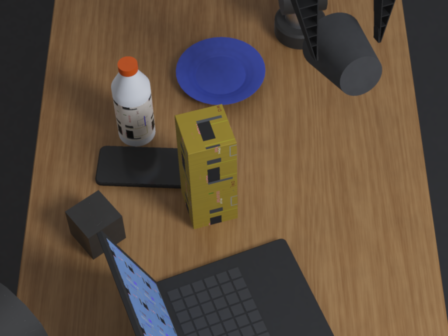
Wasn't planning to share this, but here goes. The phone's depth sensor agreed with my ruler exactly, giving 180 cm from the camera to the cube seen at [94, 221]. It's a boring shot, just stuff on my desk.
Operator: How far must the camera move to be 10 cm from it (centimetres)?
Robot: 170 cm
